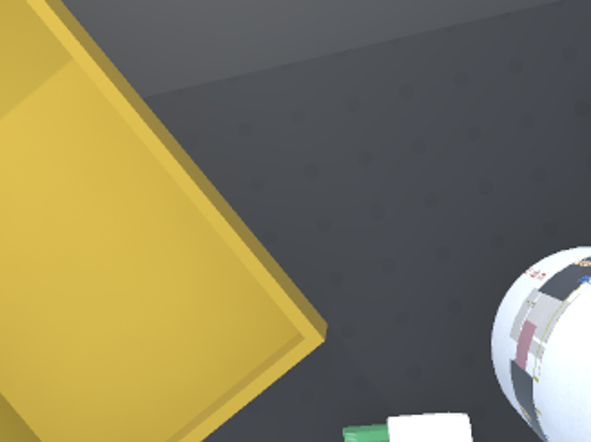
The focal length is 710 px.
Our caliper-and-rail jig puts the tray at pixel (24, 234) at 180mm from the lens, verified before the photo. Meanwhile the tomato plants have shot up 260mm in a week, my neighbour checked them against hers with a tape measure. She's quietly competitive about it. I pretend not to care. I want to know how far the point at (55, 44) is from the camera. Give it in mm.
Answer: 179mm.
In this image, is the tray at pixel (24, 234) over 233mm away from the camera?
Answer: No.
